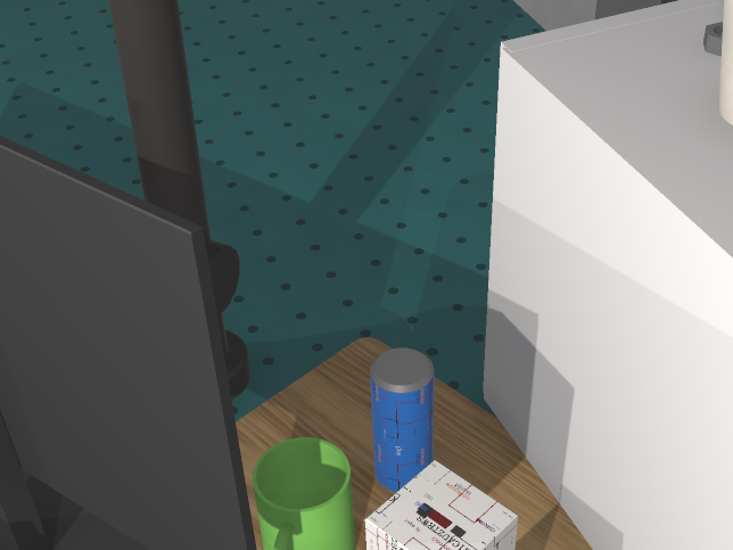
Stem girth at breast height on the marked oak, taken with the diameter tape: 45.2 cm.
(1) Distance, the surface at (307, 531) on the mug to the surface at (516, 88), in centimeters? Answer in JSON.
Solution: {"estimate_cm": 37.4}
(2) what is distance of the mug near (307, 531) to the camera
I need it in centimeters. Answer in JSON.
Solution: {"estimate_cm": 85.4}
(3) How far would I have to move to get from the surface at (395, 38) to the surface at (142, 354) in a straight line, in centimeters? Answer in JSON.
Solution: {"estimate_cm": 108.5}
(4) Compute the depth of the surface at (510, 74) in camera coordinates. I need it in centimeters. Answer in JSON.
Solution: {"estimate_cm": 82.4}
